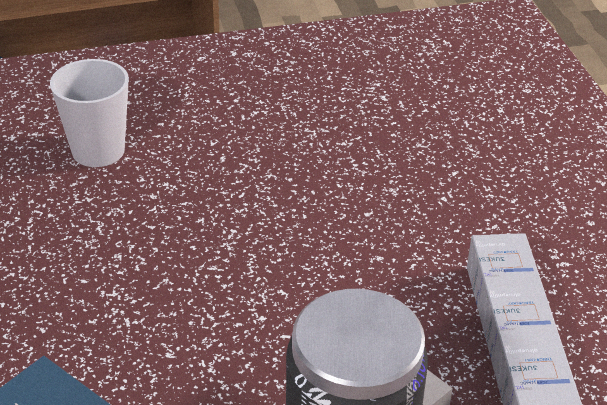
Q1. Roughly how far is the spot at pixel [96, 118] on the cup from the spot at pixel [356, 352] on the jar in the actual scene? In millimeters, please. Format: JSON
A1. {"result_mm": 416}

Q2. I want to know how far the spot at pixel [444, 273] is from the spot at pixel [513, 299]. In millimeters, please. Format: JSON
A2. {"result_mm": 84}

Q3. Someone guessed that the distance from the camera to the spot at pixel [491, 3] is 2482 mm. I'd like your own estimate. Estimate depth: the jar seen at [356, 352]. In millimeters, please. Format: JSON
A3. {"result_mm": 637}

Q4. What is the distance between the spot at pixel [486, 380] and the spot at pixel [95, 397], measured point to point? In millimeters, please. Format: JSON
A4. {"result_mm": 333}

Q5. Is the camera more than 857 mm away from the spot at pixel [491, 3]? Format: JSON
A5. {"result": true}

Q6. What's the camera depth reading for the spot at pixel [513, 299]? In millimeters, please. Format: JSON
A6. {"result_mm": 837}

